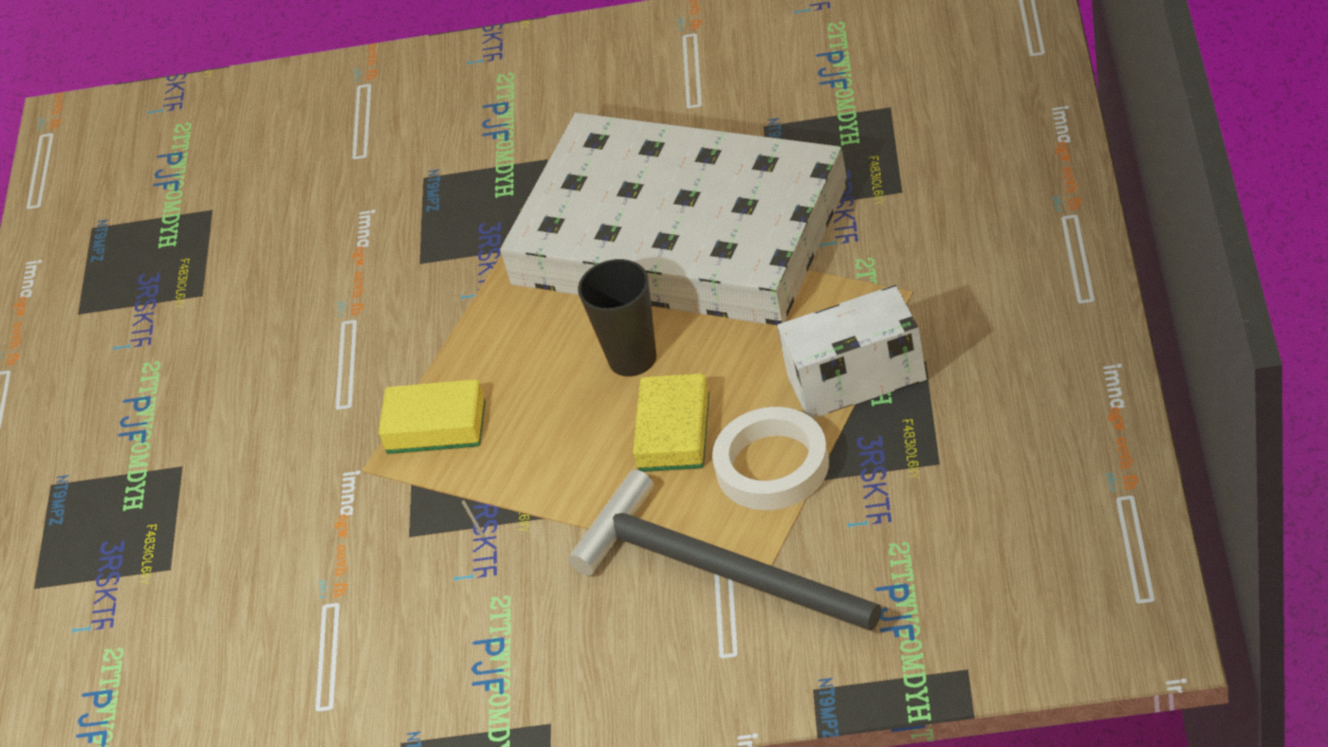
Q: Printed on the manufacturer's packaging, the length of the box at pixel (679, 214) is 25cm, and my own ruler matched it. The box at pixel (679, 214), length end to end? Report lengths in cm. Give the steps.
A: Real size ≈ 25.0 cm, as given
Answer: 25.0 cm
